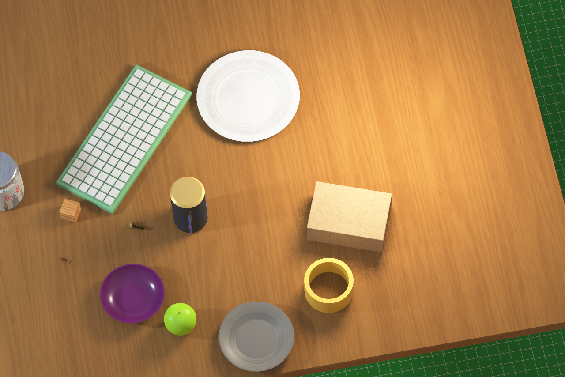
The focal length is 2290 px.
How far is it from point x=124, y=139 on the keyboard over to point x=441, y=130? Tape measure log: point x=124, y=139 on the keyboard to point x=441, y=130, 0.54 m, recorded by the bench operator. 0.54 m
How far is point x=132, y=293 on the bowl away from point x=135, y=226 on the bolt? 0.12 m
